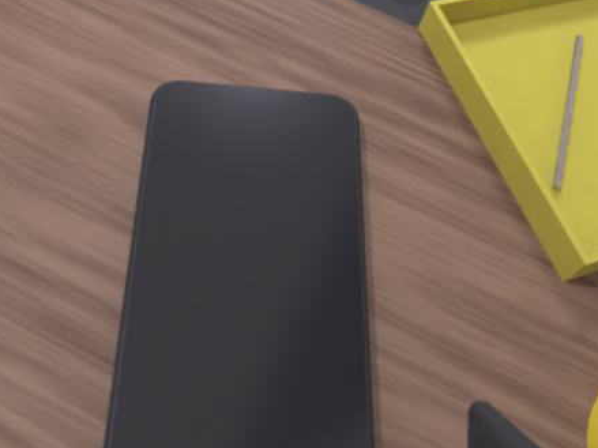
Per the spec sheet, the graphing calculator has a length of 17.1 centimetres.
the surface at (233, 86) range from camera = 23.2 centimetres
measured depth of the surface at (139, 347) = 18.5 centimetres
